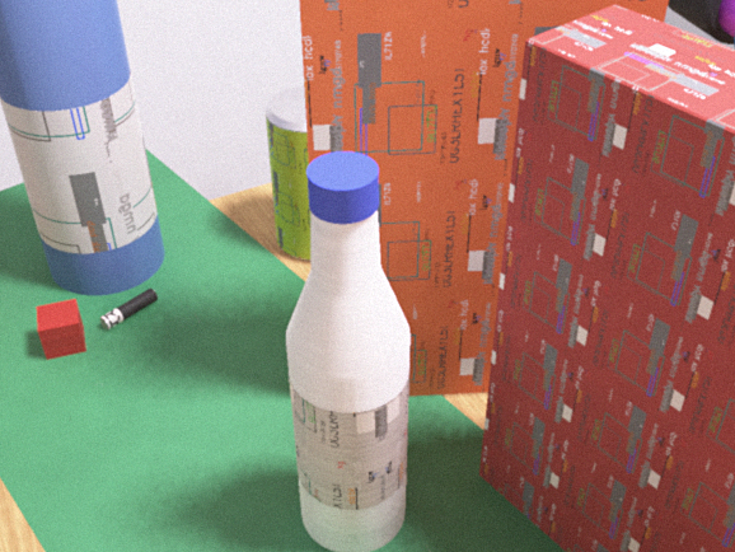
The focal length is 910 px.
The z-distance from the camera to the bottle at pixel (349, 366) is 41.3 centimetres.
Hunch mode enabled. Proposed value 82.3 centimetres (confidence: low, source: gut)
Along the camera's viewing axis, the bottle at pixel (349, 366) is 41.3 centimetres out.
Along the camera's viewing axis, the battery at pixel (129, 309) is 65.1 centimetres out.
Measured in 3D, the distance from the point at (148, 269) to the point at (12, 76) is 17.8 centimetres.
